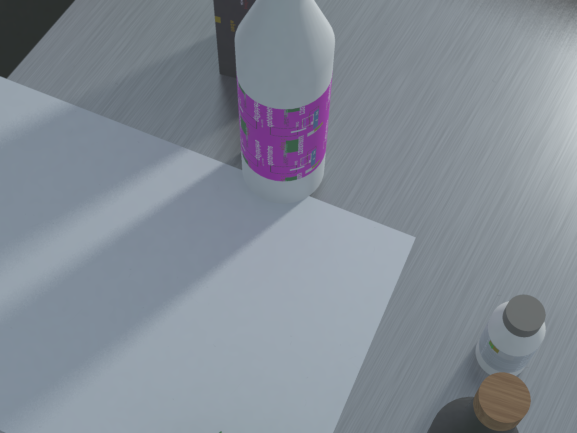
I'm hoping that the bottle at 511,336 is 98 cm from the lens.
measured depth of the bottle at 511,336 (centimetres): 74
